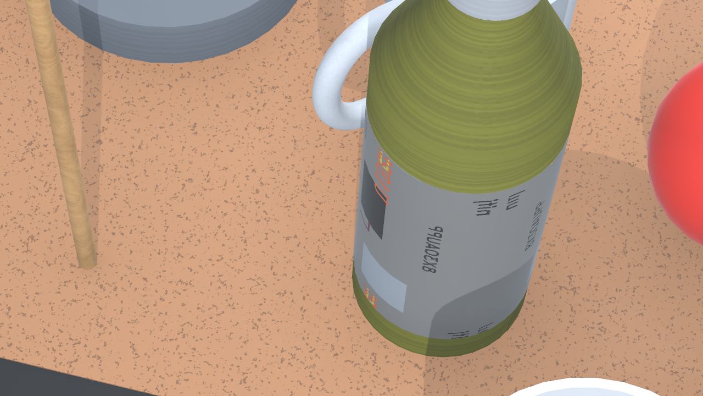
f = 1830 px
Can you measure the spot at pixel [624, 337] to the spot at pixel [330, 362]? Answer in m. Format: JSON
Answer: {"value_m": 0.104}
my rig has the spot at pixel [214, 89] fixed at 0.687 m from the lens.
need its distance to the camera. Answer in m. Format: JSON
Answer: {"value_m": 0.687}
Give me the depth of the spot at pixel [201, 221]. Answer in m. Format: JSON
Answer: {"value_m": 0.659}
